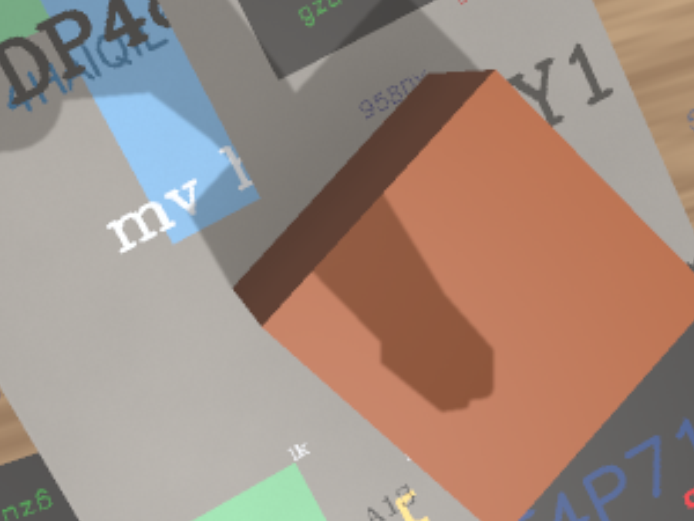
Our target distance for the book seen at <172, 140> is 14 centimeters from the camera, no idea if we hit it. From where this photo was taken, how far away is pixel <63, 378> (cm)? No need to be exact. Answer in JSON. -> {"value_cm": 26}
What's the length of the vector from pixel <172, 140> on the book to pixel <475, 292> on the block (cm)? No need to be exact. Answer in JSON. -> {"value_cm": 7}
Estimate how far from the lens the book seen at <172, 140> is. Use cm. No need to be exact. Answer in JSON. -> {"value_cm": 26}
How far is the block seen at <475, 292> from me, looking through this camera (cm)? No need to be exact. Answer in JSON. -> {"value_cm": 23}
